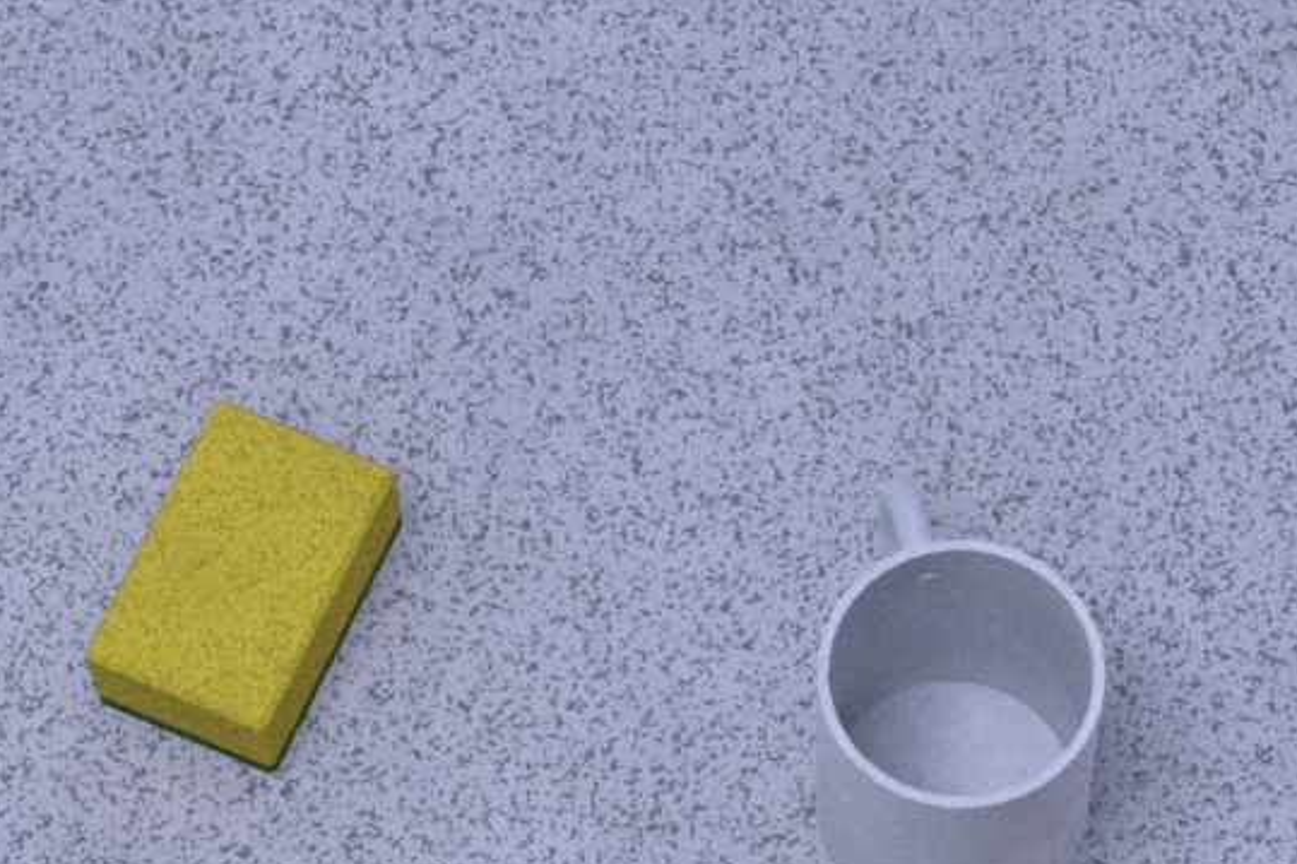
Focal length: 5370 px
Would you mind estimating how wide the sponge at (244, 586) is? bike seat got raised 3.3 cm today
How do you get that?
Distance ≈ 153.2 cm
Opposite edges: (146, 535), (346, 636)
Span in pixels = sqrt((346 - 146)^2 + (636 - 535)^2) = 224 px
True span = distance * span in pixels / focal length = 153.2 * 224 / 5370 = 6.4 cm
